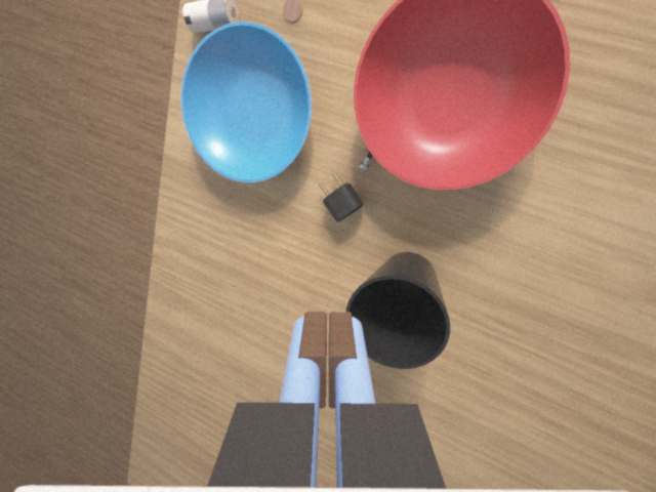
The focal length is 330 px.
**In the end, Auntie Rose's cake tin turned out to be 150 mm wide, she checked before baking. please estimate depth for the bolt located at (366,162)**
In camera coordinates, the bolt located at (366,162) has a depth of 341 mm.

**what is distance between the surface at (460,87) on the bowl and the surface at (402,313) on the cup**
Between the surface at (460,87) on the bowl and the surface at (402,313) on the cup, the distance is 223 mm.

